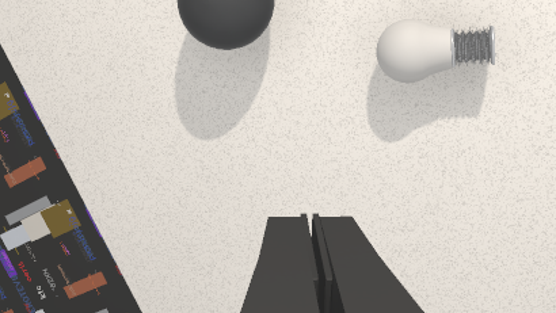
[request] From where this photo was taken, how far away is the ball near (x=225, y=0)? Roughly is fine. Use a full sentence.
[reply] In camera coordinates, the ball near (x=225, y=0) has a depth of 0.37 m.
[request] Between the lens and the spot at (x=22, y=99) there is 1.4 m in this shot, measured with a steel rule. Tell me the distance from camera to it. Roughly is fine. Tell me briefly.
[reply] The depth at the spot at (x=22, y=99) is 1.4 m.
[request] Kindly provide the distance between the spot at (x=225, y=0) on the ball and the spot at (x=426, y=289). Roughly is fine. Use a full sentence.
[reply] The direct distance between the spot at (x=225, y=0) on the ball and the spot at (x=426, y=289) works out to 0.27 m.
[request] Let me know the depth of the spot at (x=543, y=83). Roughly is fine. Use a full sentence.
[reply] The camera is separated from the spot at (x=543, y=83) by 0.4 m.
